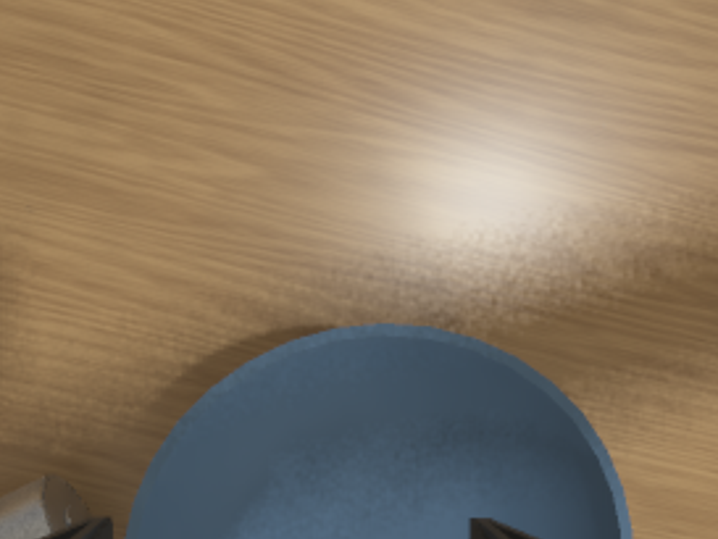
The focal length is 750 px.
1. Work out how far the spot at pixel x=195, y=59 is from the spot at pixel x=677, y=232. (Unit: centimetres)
14.6
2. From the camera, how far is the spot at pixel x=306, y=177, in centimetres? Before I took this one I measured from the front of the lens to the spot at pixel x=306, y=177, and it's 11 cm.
11
